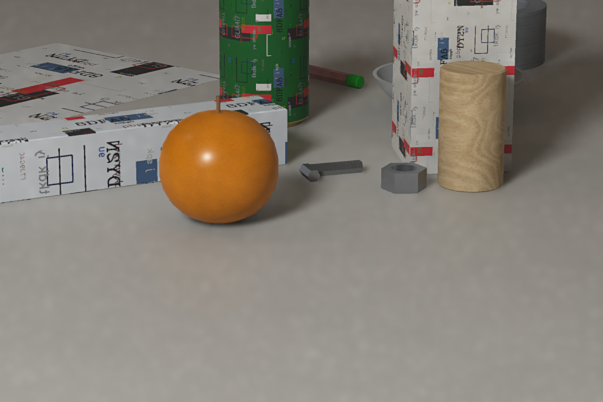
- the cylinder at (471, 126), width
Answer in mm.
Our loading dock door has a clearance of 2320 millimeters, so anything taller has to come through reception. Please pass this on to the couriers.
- Just about 41 millimeters.
